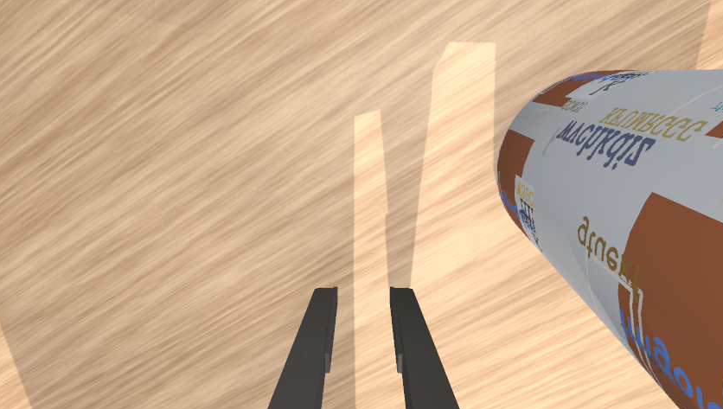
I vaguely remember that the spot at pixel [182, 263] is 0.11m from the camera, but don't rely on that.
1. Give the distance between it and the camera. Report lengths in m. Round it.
Around 0.15m
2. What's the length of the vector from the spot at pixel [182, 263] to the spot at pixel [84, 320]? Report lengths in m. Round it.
Around 0.04m
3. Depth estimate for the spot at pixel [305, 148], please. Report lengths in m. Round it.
Around 0.13m
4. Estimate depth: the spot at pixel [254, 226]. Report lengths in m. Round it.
Around 0.14m
